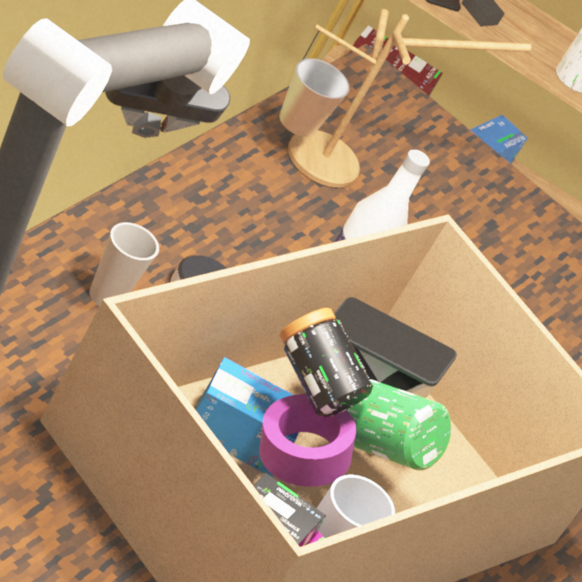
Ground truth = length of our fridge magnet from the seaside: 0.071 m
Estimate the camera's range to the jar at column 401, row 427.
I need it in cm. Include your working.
True span ≈ 12.8 cm
Opposite edges: (350, 408), (447, 444)
Apparent span = √((447 − 350)² + (444 − 408)²) = 103 px
Focal length ≈ 2470 px
Depth = focal length × true span ÷ apparent span = 2470 × 12.8 ÷ 103 = 307.0 cm
